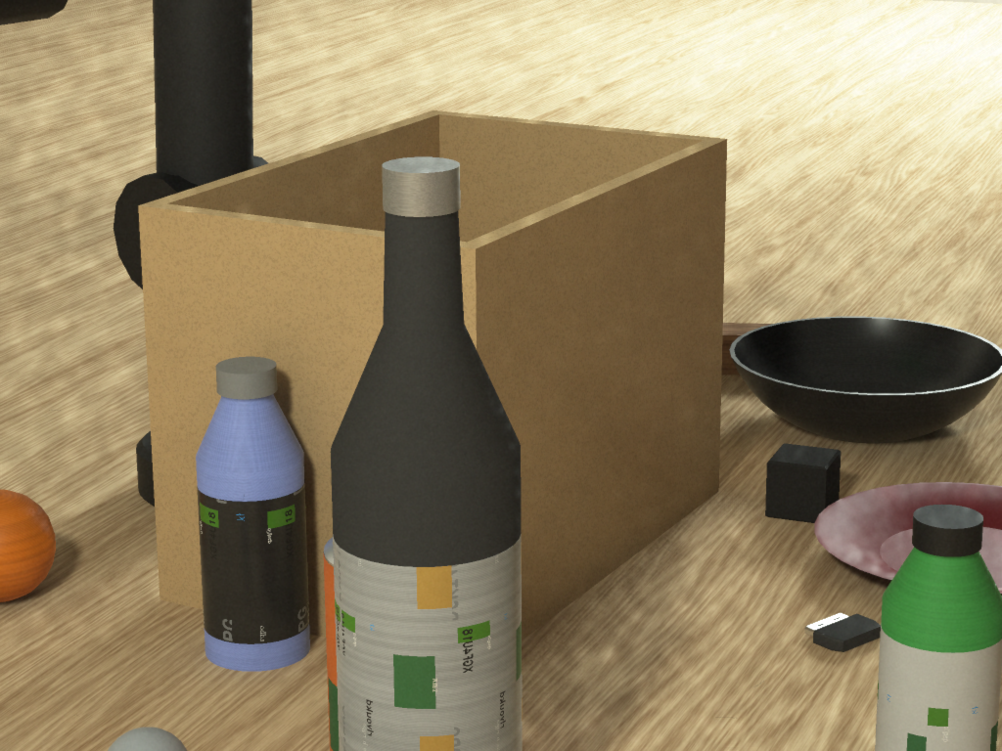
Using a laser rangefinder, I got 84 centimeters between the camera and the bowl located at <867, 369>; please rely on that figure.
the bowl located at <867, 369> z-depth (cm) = 84
